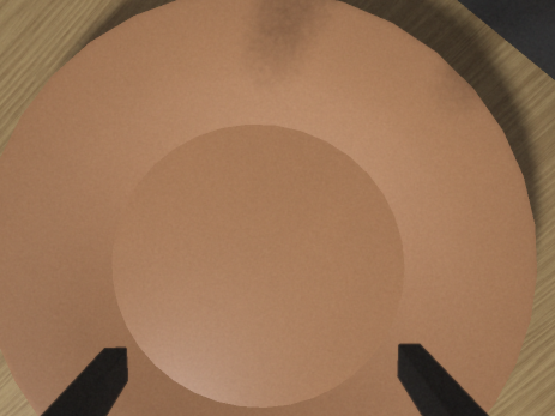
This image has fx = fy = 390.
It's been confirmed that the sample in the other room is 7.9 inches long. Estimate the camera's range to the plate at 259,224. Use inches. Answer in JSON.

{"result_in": 7.9}

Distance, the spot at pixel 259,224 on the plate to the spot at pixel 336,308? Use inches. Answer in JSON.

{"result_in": 2.4}

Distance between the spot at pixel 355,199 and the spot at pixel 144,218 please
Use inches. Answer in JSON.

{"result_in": 4.2}

